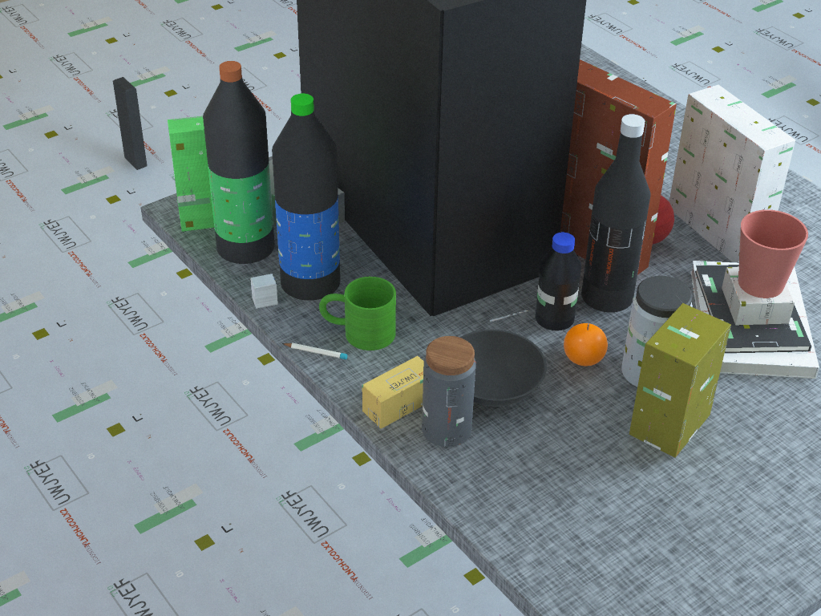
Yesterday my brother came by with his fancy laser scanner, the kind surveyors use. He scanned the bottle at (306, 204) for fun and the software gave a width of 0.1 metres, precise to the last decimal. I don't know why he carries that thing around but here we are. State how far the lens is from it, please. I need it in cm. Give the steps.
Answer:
True size: about 10.0 cm (as stated)
Edges: (275, 198), (337, 195)
Size in the image = sqrt((337 - 275)^2 + (198 - 195)^2) = 62 px
Focal length: about 1300 px
Distance = focal length * true size / size in the image = 1300 * 10.0 / 62 = 209.7 cm
